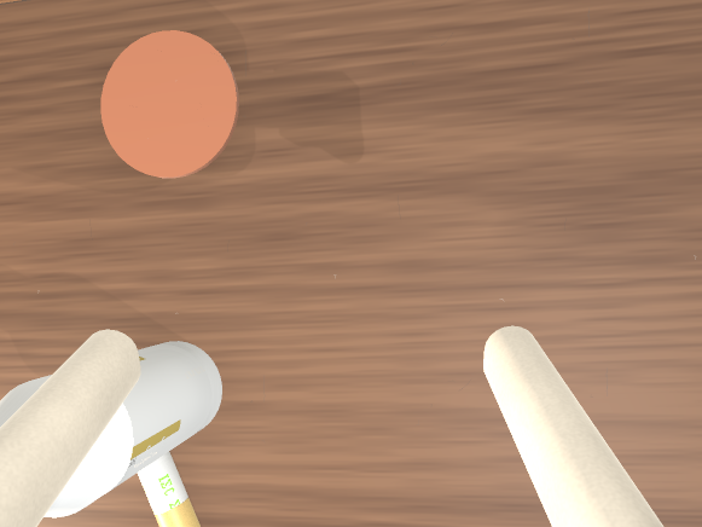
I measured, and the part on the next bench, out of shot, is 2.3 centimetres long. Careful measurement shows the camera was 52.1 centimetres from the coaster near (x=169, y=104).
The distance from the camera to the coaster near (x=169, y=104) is 52.1 centimetres.
